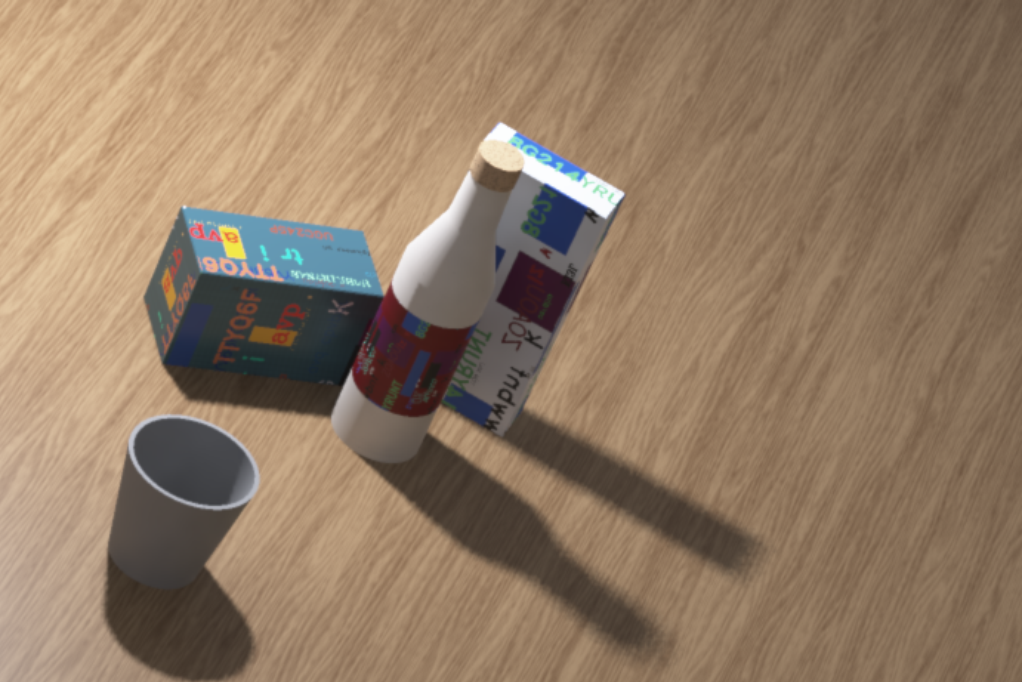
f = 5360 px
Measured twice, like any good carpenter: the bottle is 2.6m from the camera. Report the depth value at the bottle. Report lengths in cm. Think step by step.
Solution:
Depth ≈ 260.0 cm (your figure)
There's nothing to calculate: the depth is 260.0 cm.
